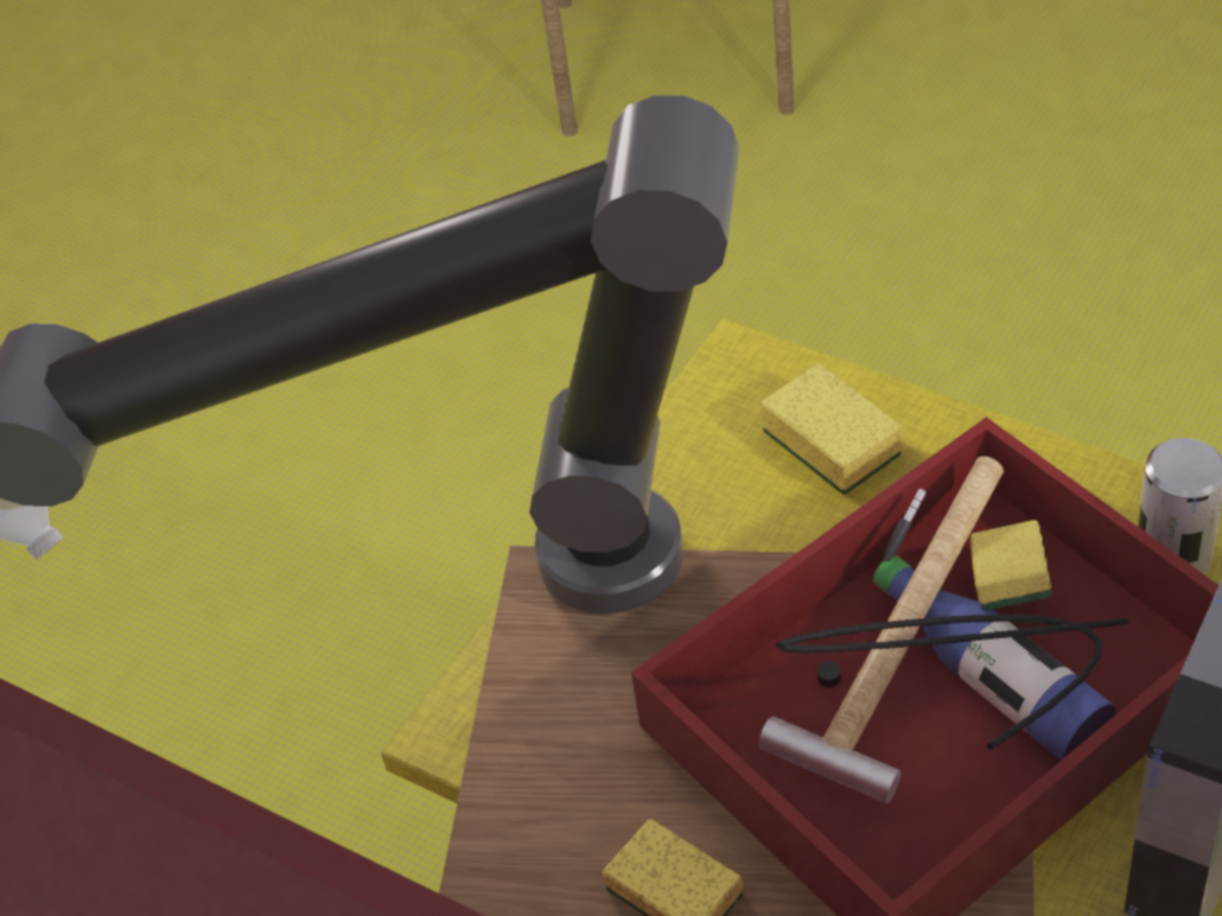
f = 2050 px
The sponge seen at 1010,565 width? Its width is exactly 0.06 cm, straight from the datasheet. That 0.06 cm doesn't fit this picture. I'd estimate 0.06 m.
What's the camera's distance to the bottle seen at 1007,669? 1.62 m
